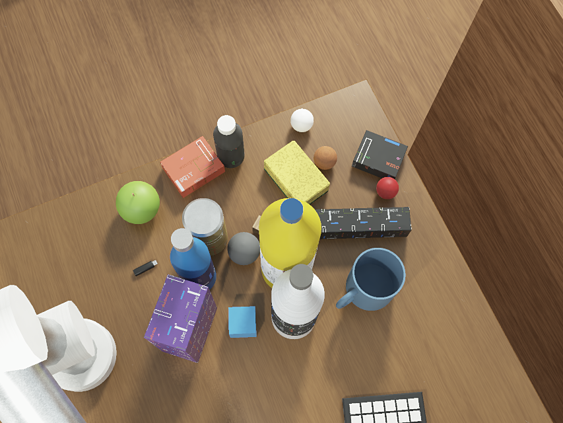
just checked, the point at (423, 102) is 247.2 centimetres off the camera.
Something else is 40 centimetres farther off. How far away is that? 287.2 centimetres
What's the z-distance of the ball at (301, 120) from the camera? approx. 142.5 centimetres
